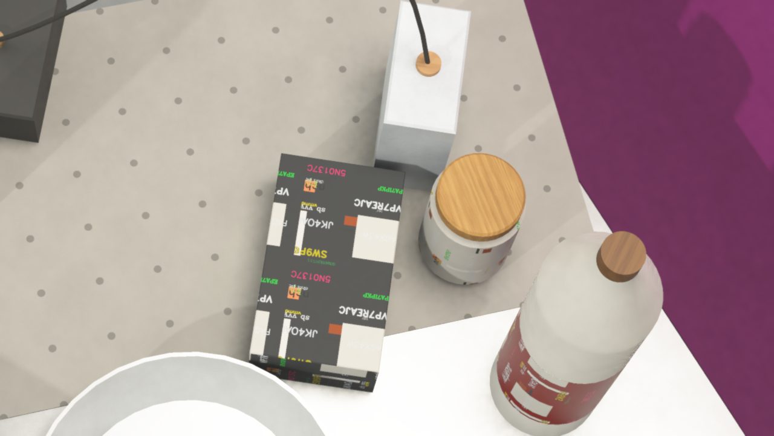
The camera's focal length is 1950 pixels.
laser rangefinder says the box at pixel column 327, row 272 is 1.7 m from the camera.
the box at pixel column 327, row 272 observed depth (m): 1.7
